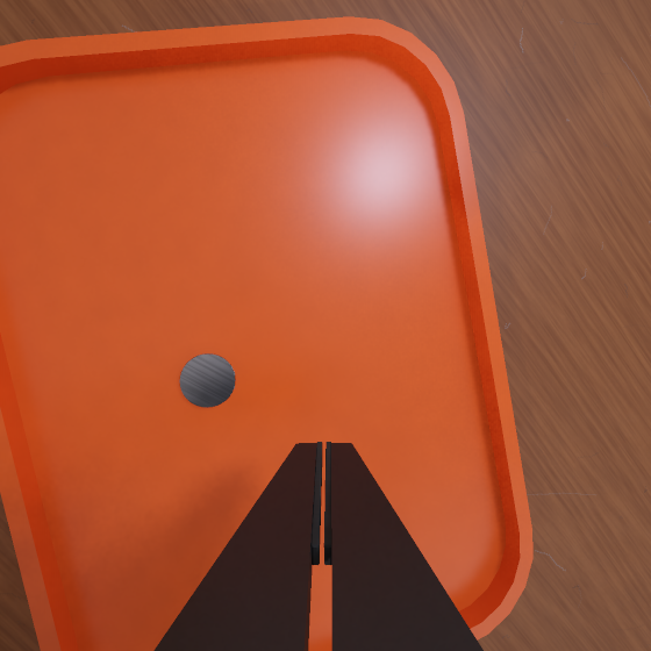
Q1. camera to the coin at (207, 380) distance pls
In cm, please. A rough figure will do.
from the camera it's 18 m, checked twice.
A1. That 18 m doesn't fit this picture. I'd estimate 18 centimeters.

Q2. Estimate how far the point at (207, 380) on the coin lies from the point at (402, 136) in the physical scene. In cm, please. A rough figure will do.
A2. 15 centimeters.

